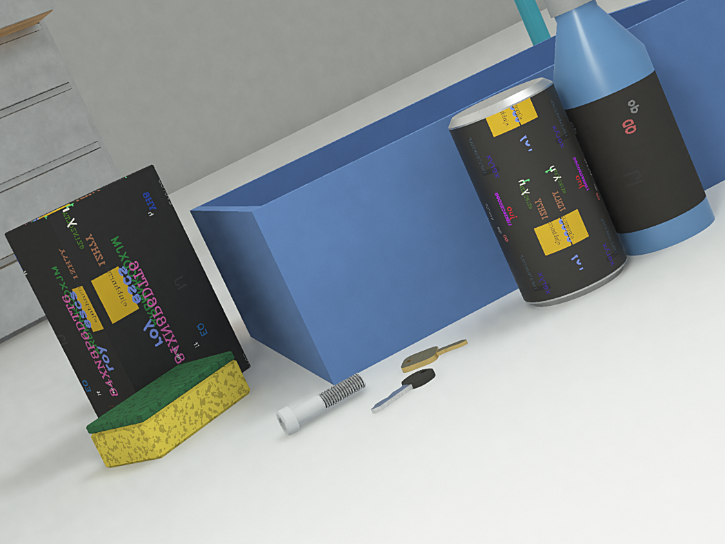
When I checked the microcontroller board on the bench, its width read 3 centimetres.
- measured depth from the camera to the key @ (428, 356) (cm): 72.1
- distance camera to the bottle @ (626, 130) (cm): 71.8
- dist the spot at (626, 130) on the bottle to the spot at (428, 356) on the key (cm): 17.5
